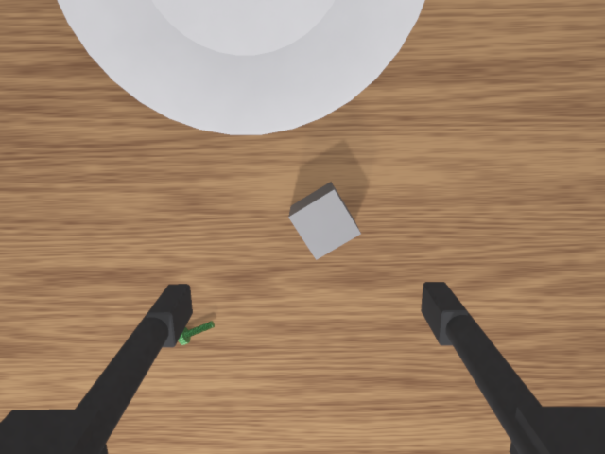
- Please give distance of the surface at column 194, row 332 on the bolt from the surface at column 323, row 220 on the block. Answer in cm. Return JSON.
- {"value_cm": 15}
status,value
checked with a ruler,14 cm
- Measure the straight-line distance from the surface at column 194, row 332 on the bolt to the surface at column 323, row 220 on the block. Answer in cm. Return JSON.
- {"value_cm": 14}
